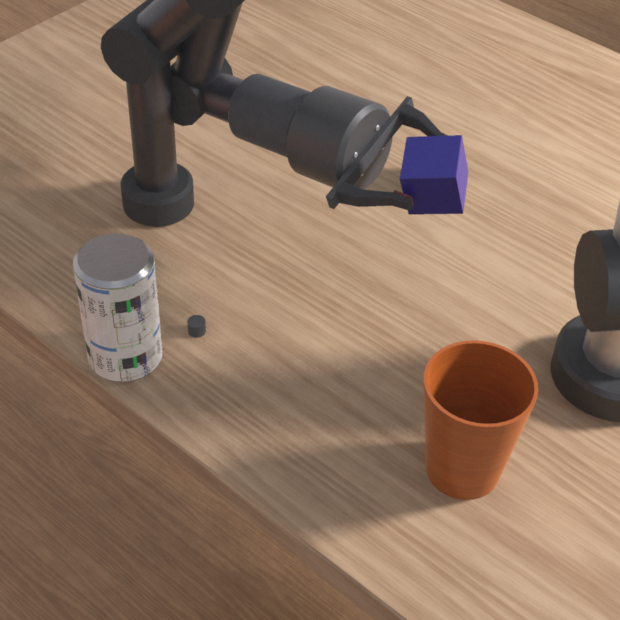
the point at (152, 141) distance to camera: 108cm.
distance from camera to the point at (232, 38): 139cm.
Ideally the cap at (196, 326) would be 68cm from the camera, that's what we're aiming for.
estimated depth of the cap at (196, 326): 103cm.
